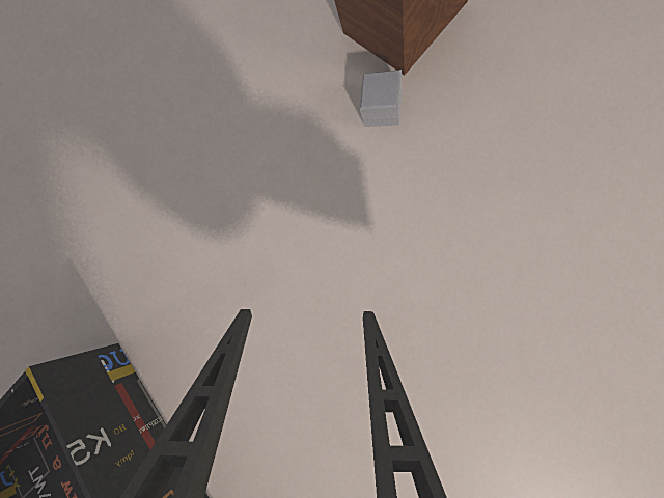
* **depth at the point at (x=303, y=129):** 16.9 cm
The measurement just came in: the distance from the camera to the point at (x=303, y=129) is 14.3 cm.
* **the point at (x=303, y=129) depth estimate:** 14.3 cm
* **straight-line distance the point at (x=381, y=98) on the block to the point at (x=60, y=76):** 24.3 cm
